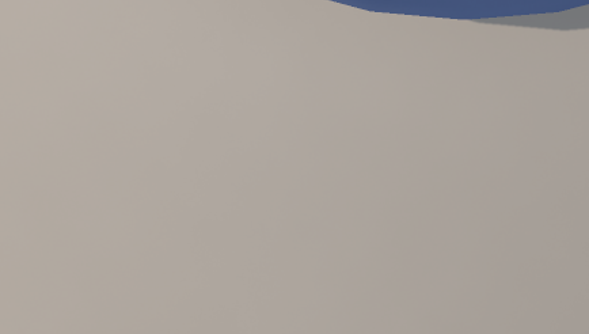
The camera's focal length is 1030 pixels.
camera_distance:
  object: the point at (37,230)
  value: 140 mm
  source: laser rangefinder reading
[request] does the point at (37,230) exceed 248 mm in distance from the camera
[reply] No.
